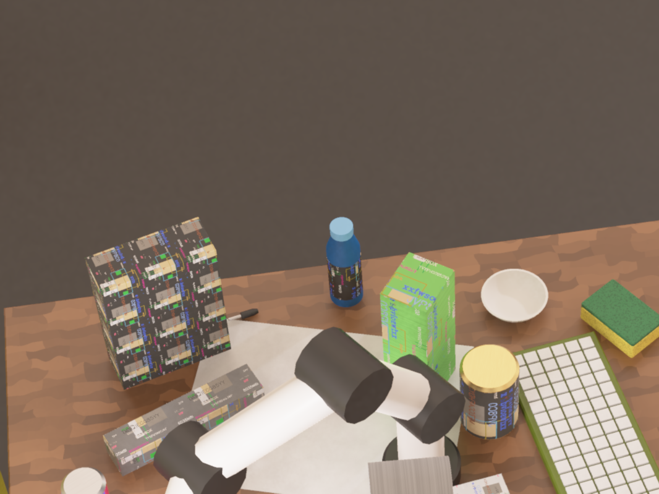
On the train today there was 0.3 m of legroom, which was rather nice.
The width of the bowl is 0.09 m.
